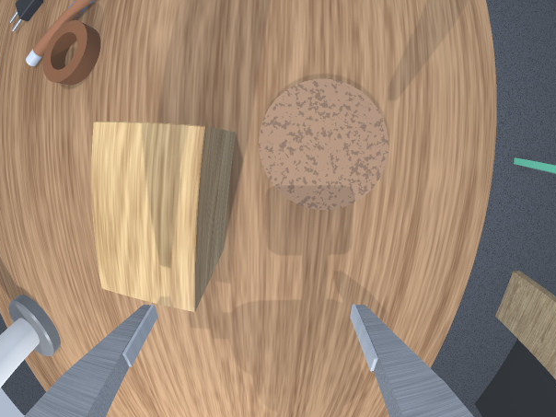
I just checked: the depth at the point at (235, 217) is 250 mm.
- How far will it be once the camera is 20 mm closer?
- 230 mm
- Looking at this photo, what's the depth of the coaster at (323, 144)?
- 227 mm
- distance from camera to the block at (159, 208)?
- 140 mm
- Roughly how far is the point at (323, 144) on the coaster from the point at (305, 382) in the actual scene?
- 314 mm
